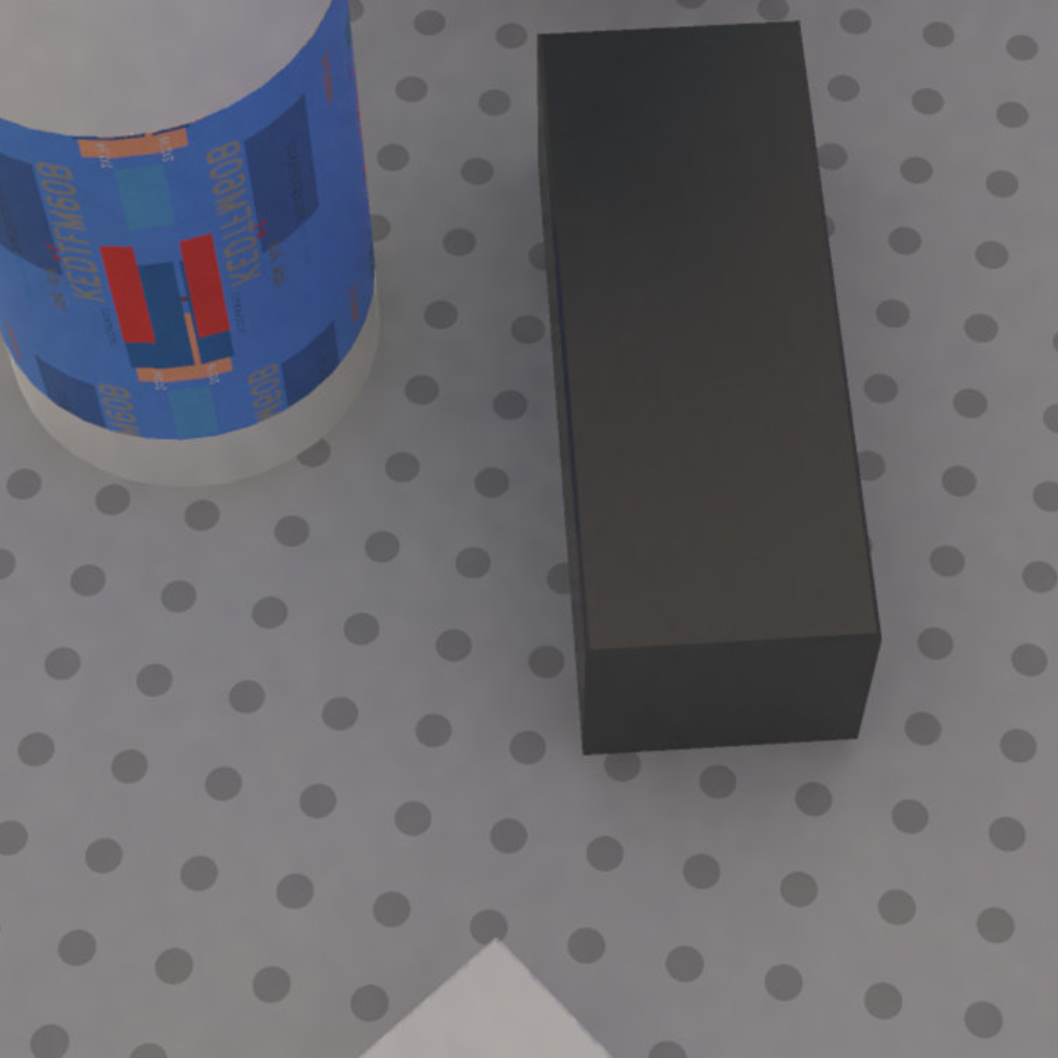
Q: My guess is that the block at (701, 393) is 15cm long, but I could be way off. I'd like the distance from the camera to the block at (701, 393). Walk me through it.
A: Real size ≈ 11.1 cm
Edges: (681, 26), (735, 745)
Apparent size = √((735 − 681)² + (745 − 26)²) = 721 px
Focal length ≈ 2780 px
Distance = focal length × real size / apparent size = 2780 × 11.1 / 721 = 42.8 cm
